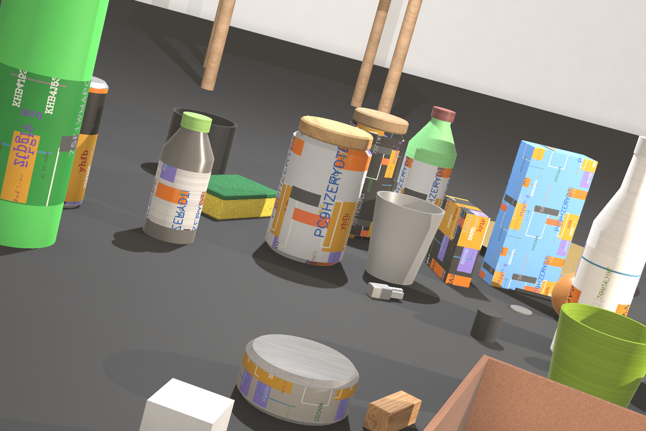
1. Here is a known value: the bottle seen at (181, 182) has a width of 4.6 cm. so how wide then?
4.6 cm
